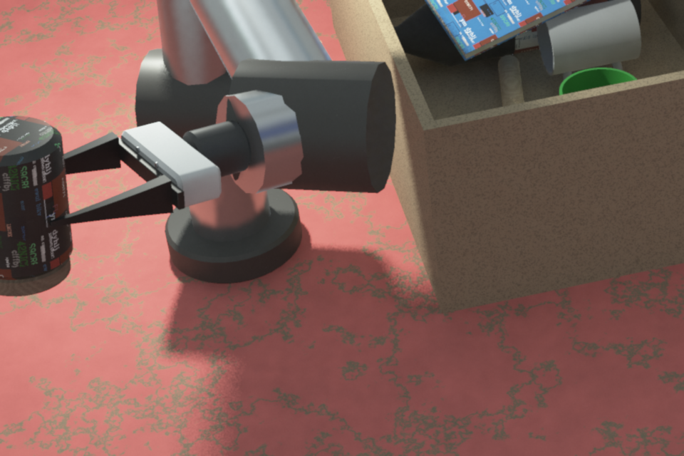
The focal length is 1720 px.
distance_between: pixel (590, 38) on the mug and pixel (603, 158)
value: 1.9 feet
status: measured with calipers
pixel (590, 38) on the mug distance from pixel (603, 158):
1.9 feet
